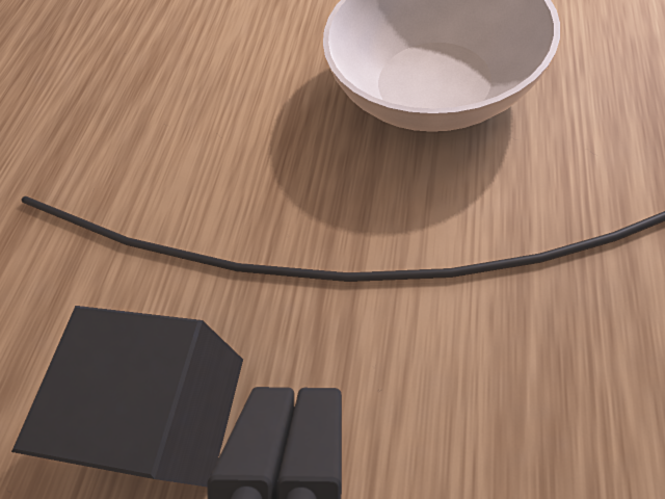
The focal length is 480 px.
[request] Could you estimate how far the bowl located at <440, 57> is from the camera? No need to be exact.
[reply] Approx. 29cm
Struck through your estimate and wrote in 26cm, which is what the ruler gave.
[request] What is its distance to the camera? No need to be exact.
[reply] 26cm
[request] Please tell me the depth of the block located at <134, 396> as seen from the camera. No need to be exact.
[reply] Approx. 15cm
